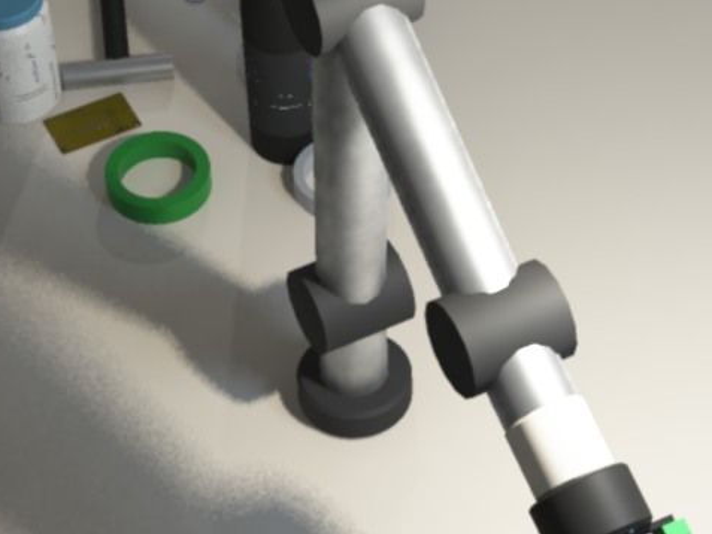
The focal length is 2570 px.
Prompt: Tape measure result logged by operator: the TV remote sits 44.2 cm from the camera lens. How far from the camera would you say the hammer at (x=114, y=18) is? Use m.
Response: approximately 2.63 m

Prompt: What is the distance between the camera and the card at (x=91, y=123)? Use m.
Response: approximately 2.56 m

